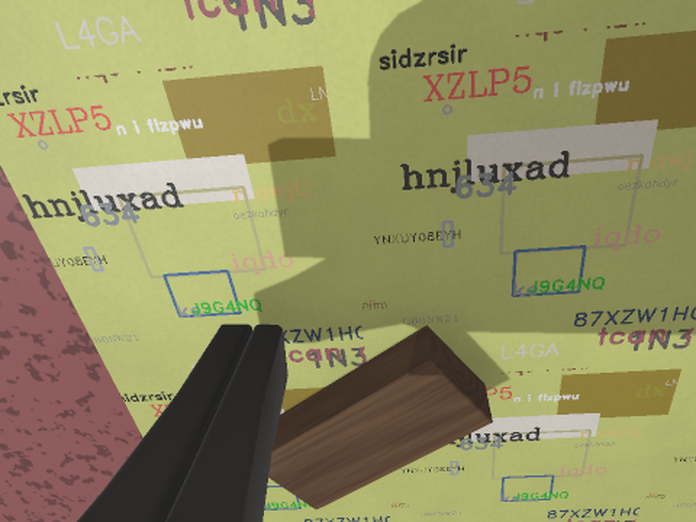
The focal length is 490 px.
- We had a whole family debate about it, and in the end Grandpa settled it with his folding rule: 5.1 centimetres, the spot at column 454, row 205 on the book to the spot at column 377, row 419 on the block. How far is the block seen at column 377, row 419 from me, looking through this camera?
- 10.9 centimetres
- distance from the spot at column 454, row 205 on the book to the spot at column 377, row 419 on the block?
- 5.1 centimetres
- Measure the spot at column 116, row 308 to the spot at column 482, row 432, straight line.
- 9.5 centimetres
